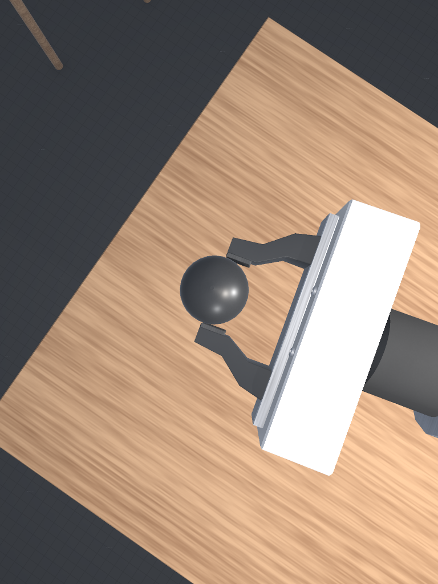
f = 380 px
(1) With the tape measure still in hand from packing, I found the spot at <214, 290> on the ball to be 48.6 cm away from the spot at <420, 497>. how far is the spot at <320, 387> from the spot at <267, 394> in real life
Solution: Approx. 3 cm.
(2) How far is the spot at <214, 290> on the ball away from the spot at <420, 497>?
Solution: 48.6 cm.
